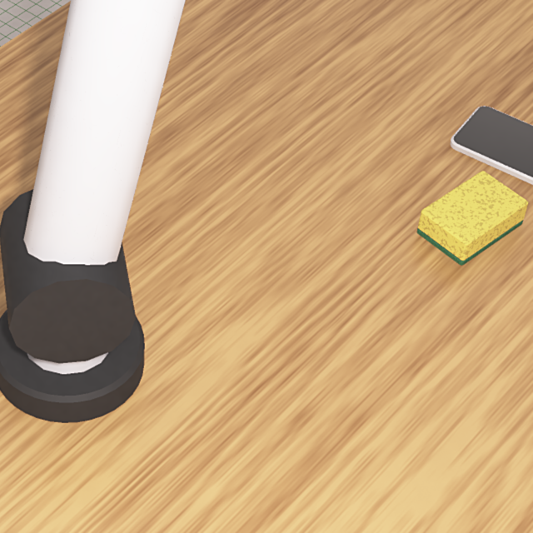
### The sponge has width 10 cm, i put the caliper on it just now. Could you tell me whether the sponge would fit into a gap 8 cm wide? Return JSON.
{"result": false}

